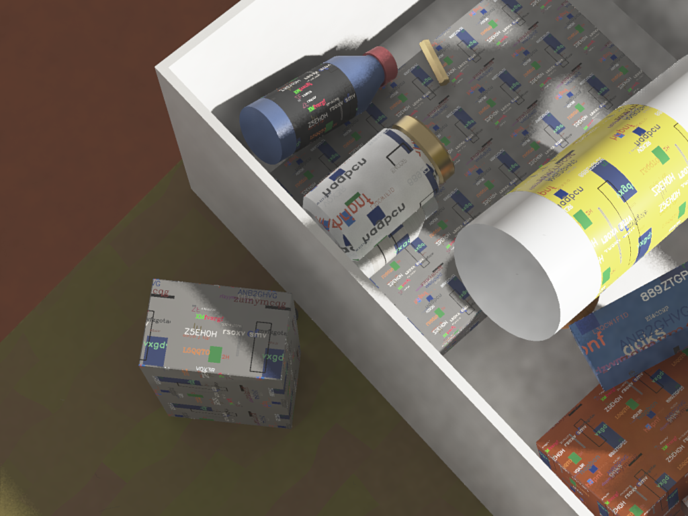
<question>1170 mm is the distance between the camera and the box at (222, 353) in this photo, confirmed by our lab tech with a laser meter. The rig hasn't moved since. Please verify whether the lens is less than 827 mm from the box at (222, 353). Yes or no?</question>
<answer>No.</answer>
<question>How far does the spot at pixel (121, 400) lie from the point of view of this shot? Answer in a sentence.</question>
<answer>The range from the camera to the spot at pixel (121, 400) is 1367 mm.</answer>
